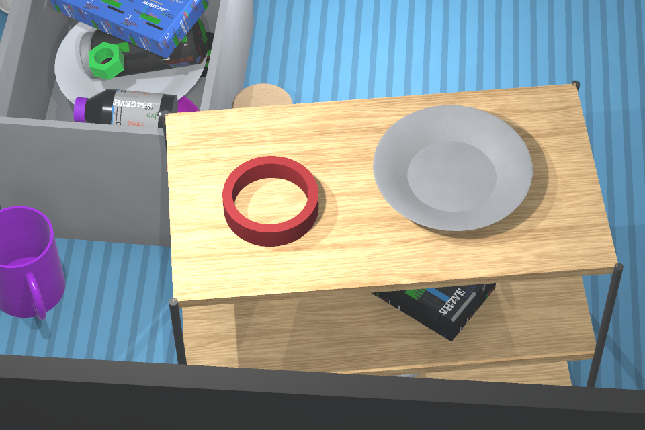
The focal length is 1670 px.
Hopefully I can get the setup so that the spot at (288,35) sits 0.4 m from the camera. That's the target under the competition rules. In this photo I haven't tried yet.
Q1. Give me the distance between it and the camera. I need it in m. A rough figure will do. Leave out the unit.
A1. 2.3

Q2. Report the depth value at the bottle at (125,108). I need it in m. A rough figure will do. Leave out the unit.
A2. 2

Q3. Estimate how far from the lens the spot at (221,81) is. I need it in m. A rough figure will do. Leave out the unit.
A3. 2

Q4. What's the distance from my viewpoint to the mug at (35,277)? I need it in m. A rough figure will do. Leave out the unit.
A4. 1.9

